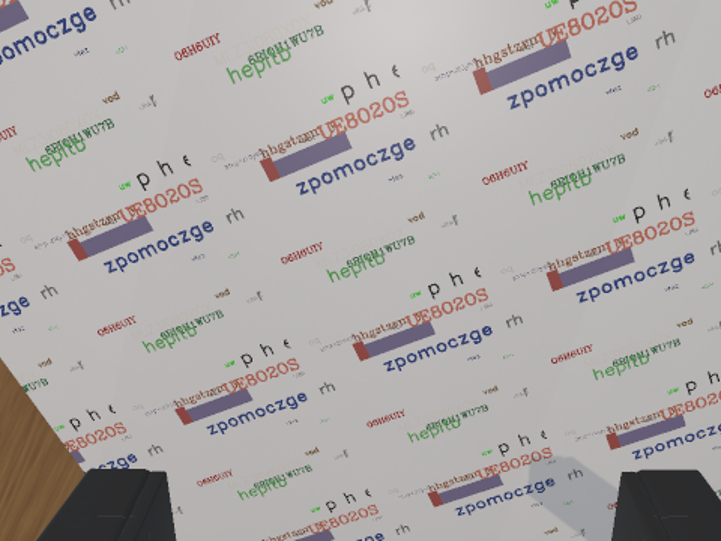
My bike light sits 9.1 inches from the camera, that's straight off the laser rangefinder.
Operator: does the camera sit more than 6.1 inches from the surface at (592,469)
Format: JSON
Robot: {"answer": true}
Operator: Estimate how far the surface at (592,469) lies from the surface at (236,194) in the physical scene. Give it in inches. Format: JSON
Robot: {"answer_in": 4.9}
